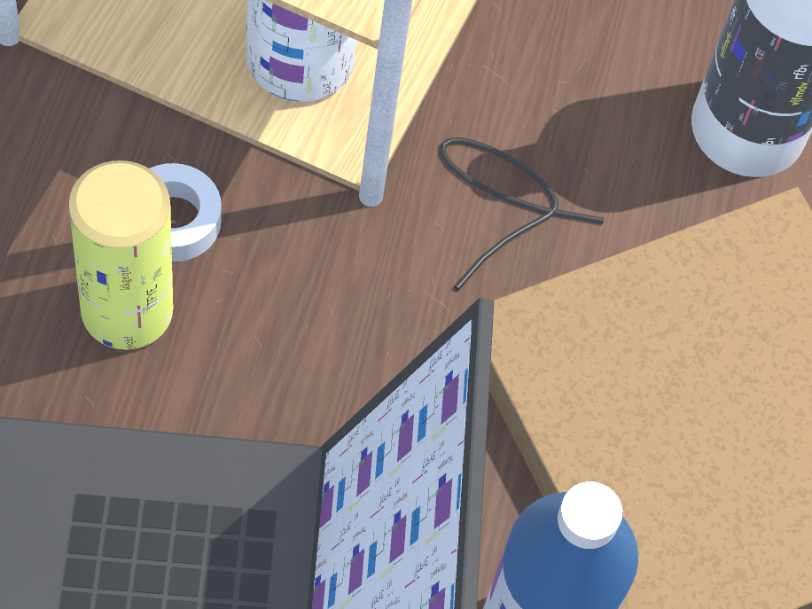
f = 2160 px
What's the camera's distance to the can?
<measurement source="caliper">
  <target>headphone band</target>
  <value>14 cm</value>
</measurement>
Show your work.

Actual span ≈ 5.2 cm
Edges: (74, 257), (171, 252)
Span in pixels = √((171 - 74)² + (257 - 252)²) = 97 px
Distance from the camera = focal length × actual span / span in pixels = 2160 × 5.2 / 97 = 115.8 cm
